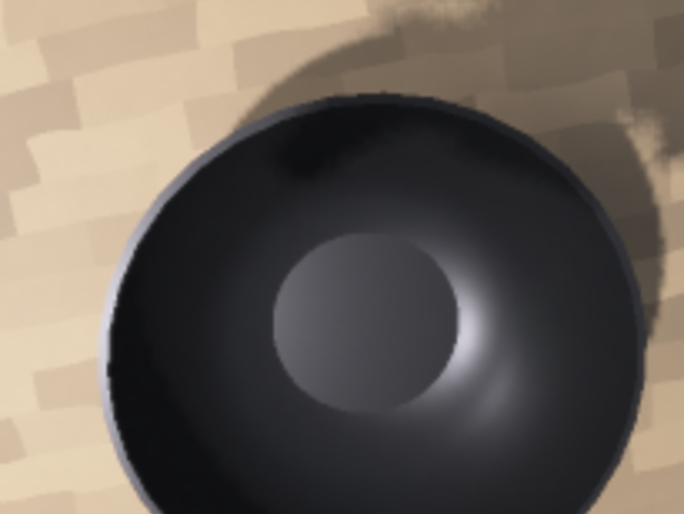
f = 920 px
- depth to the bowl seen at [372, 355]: 336 mm
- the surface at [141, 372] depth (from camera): 296 mm
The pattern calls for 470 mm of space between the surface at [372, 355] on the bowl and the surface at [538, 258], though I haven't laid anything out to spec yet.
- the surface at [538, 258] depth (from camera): 311 mm
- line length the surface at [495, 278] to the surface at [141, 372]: 128 mm
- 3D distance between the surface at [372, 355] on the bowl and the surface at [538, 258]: 71 mm
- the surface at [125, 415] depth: 283 mm
